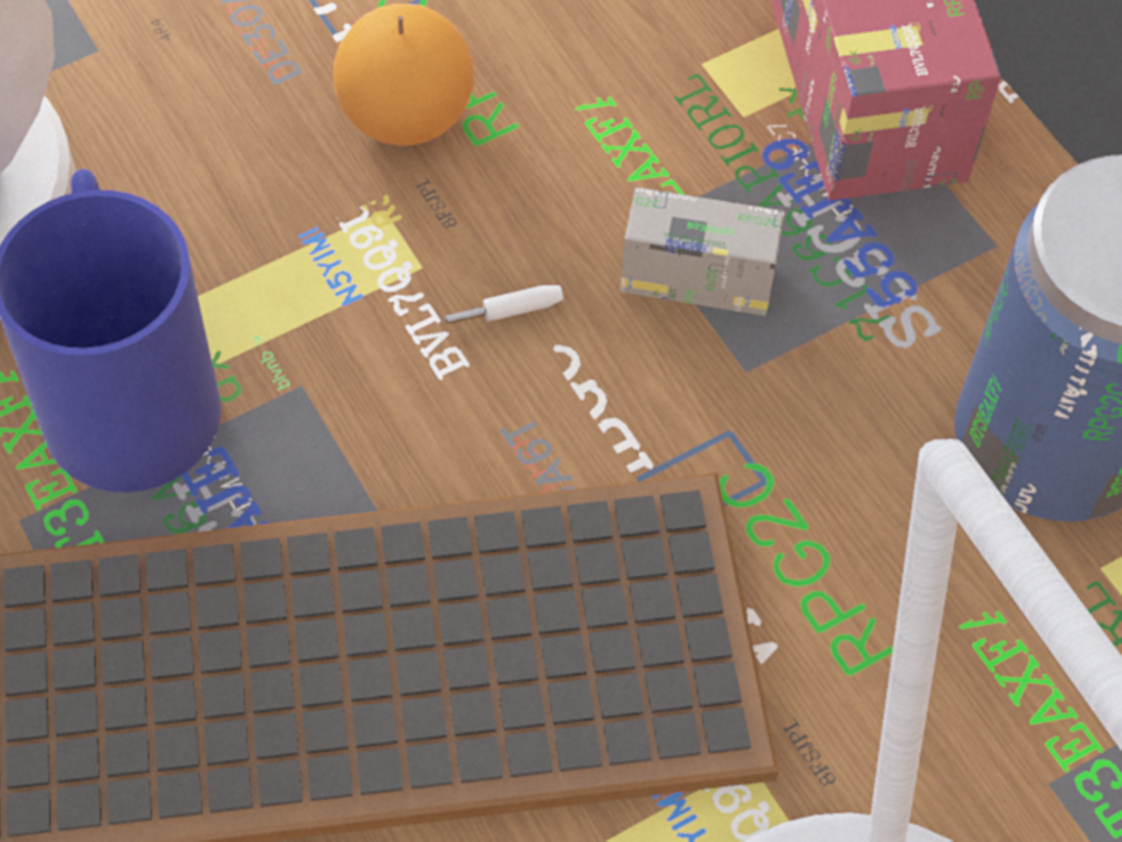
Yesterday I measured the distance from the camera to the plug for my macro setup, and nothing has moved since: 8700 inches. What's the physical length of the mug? 5.1 inches.
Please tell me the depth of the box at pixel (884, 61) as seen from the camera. 36 inches.
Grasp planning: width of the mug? 2.9 inches.
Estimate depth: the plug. Roughly 36.8 inches. The 8700 inches figure must have the wrong number or unit.
